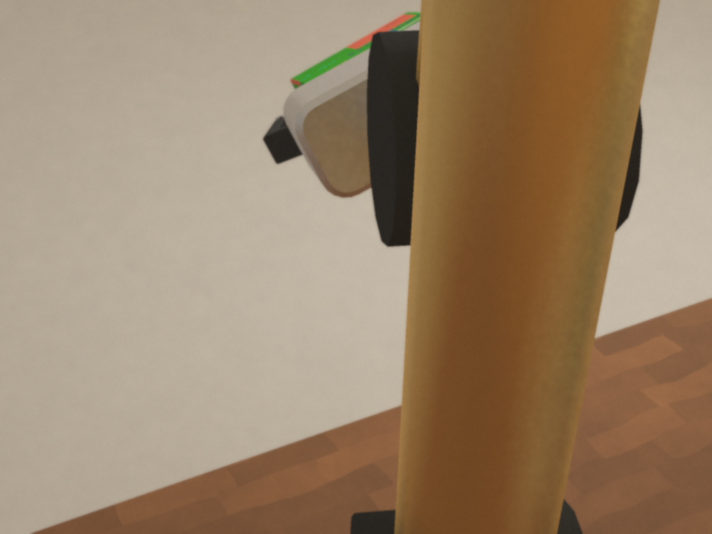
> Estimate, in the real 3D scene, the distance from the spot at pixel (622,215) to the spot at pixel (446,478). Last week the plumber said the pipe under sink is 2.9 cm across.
12.7 cm
